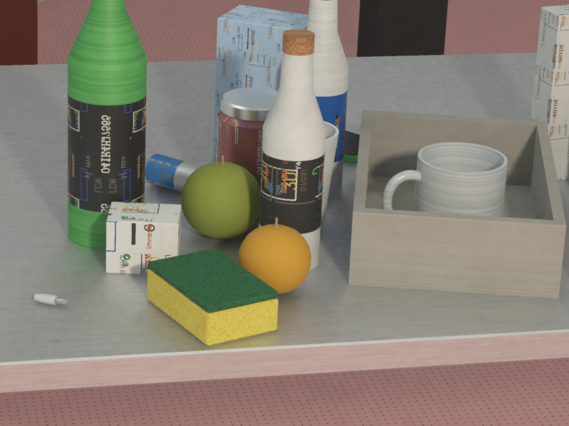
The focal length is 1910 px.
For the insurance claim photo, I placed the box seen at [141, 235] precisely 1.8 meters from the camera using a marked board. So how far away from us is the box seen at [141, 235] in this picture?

1.8 meters

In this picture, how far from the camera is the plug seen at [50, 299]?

1.74 meters

